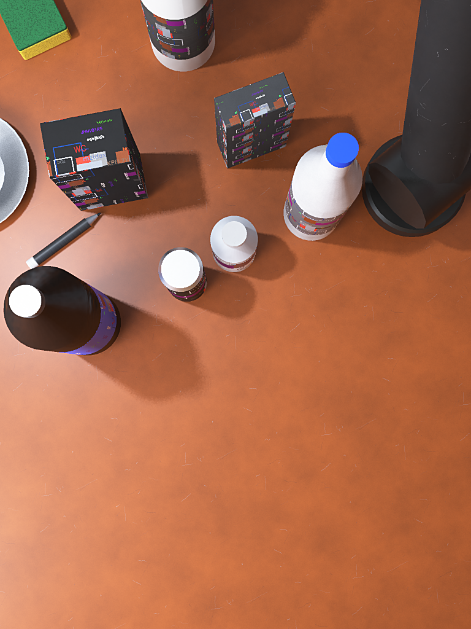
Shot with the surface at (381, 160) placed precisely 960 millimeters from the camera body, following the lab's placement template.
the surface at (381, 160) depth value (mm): 960
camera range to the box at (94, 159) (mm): 910
